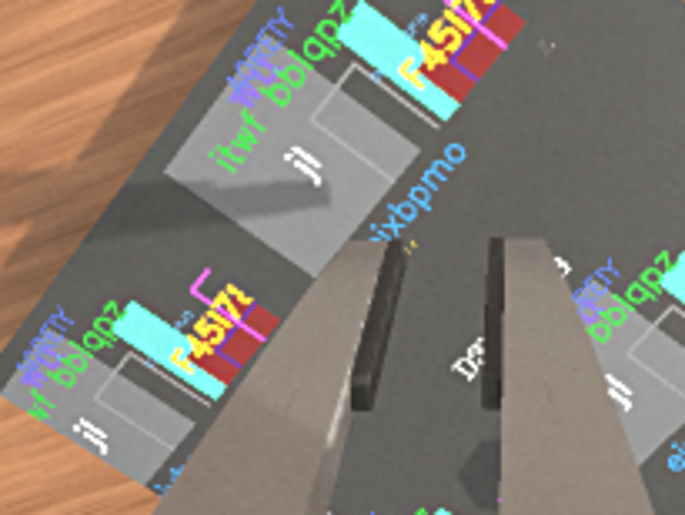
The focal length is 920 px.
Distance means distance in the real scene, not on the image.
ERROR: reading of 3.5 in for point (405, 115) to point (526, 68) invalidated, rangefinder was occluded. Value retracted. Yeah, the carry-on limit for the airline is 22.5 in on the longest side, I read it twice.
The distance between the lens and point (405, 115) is 6.3 in.
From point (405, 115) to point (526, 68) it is 0.9 in.
